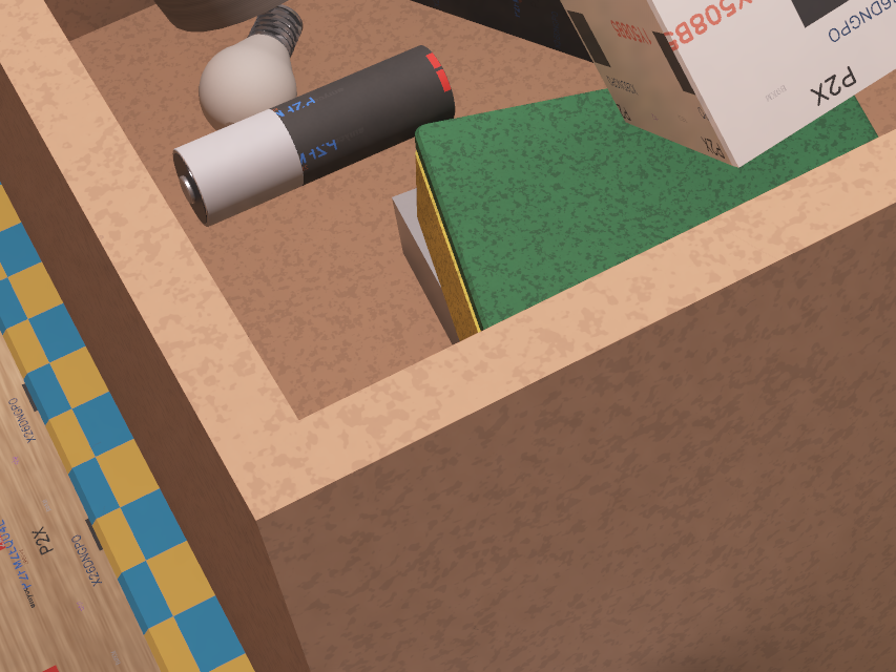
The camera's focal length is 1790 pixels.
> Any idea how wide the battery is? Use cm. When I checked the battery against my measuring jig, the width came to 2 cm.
2 cm
